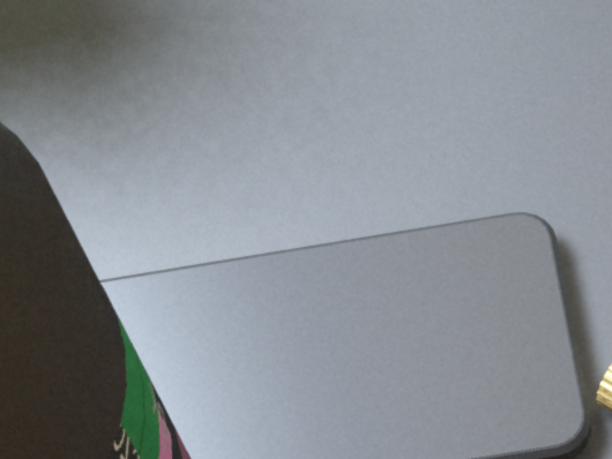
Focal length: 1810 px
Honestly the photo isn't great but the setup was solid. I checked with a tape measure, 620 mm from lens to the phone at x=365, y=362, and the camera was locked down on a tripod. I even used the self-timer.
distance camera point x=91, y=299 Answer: 382 mm
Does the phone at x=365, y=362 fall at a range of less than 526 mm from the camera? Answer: no
